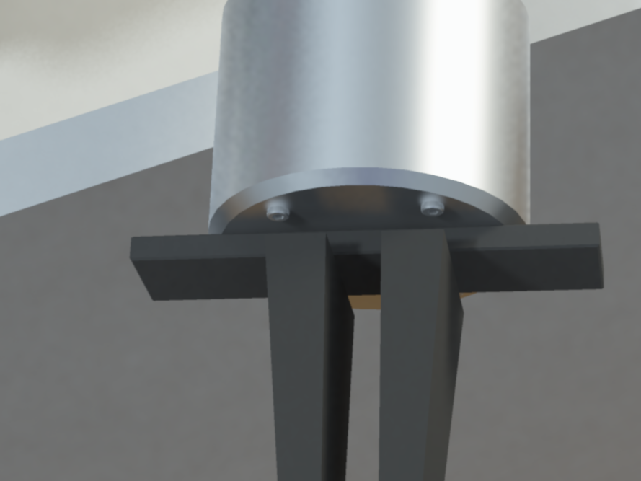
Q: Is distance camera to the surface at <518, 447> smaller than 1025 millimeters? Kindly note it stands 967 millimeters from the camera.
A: Yes
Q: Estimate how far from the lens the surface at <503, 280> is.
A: 454 millimeters
